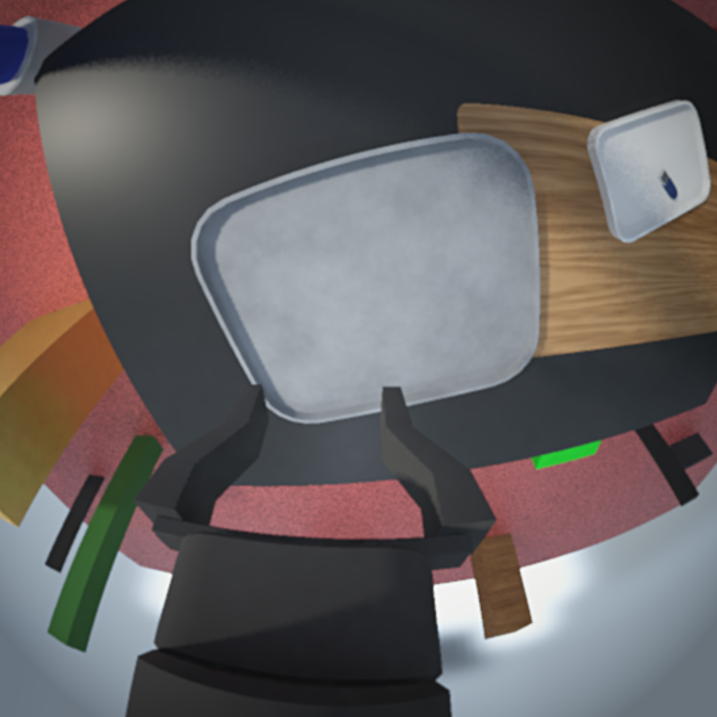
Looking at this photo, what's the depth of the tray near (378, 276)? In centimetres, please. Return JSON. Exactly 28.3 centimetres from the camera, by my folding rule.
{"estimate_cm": 28.3}
